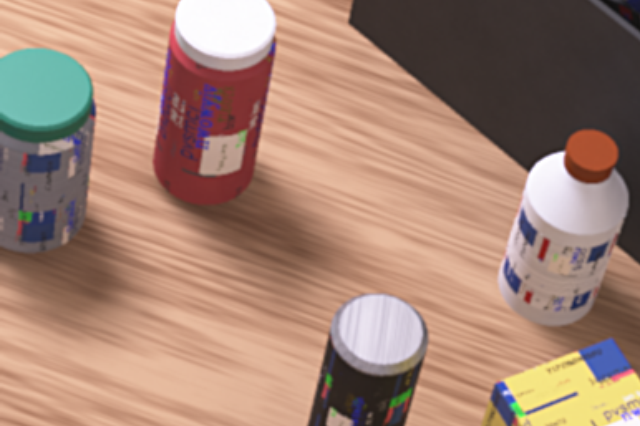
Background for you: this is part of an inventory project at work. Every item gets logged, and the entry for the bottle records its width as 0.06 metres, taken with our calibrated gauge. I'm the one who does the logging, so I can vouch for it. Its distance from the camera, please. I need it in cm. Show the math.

True size = 6.0 cm (as stated)
Endpoints: (517, 210), (613, 242)
Size in pixels = √((613 − 517)² + (242 − 210)²) = 101 px
Focal length ≈ 2600 px
Distance from the camera = focal length × true size / size in pixels = 2600 × 6.0 / 101 = 154.5 cm
